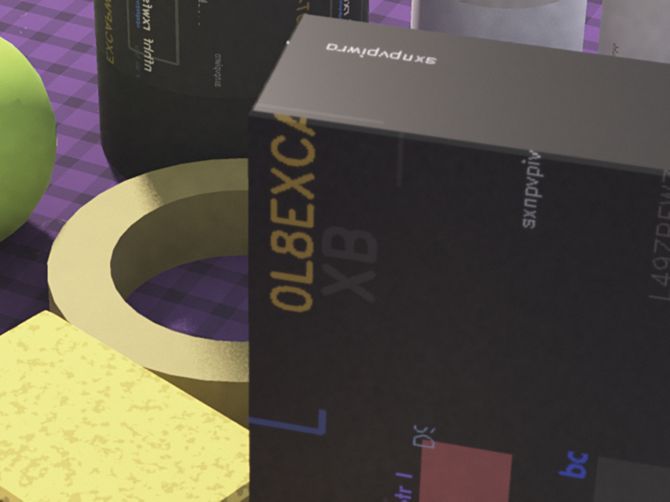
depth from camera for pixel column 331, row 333 44 centimetres
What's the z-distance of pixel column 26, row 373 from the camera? 58.4 centimetres
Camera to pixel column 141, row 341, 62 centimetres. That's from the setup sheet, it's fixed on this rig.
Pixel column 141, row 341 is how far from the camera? 62 centimetres
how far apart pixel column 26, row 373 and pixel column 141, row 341 4.6 centimetres
